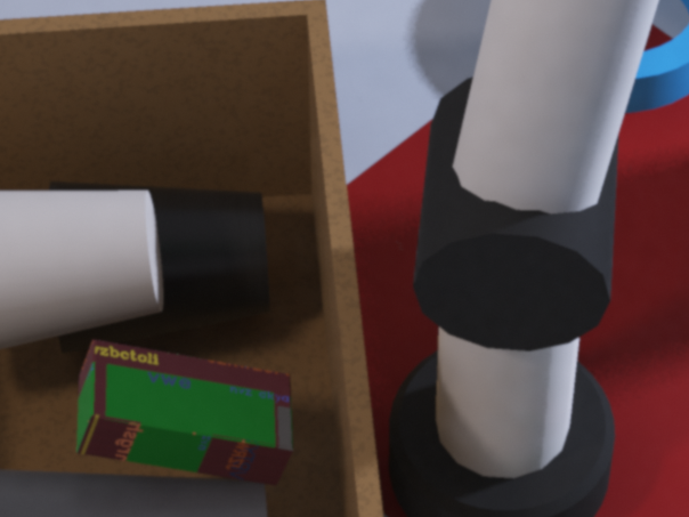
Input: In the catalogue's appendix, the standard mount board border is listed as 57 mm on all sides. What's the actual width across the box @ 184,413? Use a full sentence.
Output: The width of the box @ 184,413 is 42 mm.
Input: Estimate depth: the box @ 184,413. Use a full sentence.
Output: In camera coordinates, the box @ 184,413 has a depth of 969 mm.
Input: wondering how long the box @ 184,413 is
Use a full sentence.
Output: The true length of the box @ 184,413, not its pixel size, is 79 mm.
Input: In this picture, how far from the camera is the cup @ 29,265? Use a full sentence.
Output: The camera sees the cup @ 29,265 at a depth of 995 mm.
